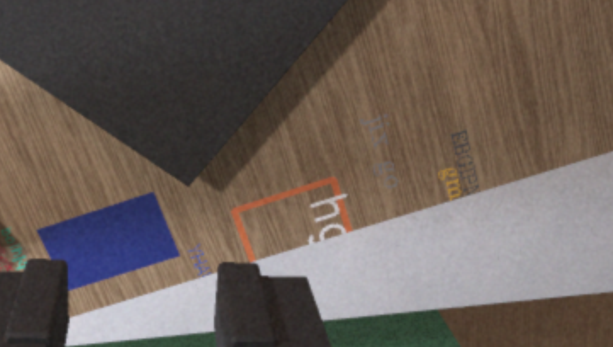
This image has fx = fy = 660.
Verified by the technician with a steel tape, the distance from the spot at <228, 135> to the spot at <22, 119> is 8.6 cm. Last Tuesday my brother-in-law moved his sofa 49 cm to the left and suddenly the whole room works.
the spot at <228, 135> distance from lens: 25.7 cm
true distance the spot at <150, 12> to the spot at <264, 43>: 4.3 cm
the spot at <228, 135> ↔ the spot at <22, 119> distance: 8.6 cm
